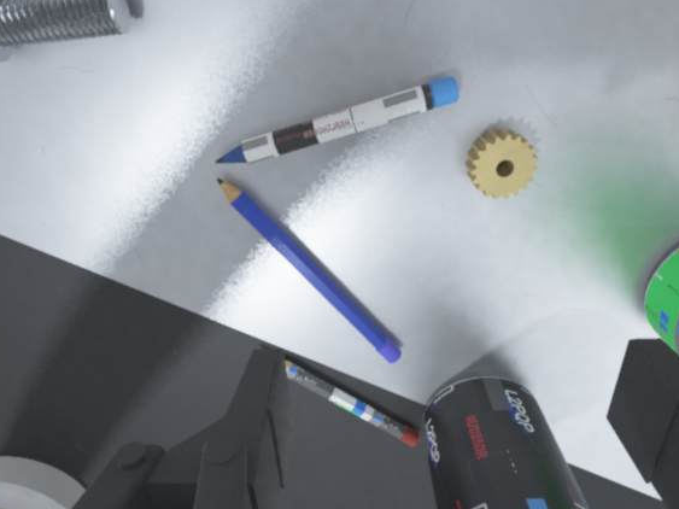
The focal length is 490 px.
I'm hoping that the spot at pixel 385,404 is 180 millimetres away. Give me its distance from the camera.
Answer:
276 millimetres
